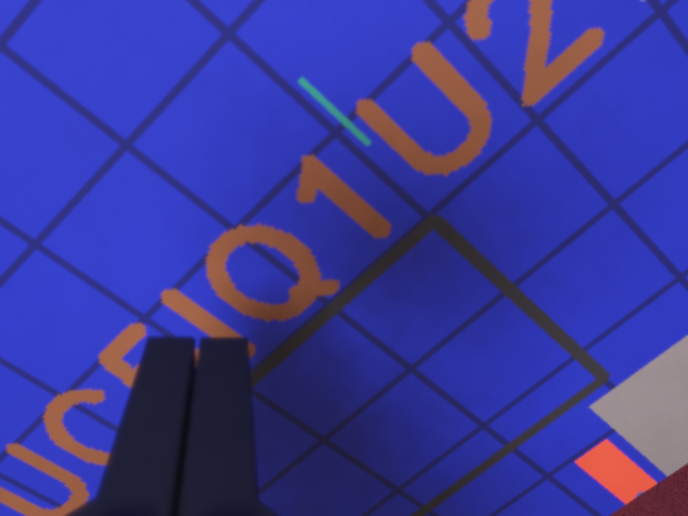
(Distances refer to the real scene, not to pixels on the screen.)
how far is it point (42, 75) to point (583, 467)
Roughly 20 centimetres
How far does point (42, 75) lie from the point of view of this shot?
Roughly 17 centimetres
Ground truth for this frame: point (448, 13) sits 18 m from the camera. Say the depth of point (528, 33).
Roughly 19 centimetres
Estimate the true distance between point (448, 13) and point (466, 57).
Roughly 1 centimetre
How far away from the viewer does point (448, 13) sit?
That 18 m doesn't fit this picture. I'd estimate 18 centimetres.
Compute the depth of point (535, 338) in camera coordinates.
Roughly 23 centimetres
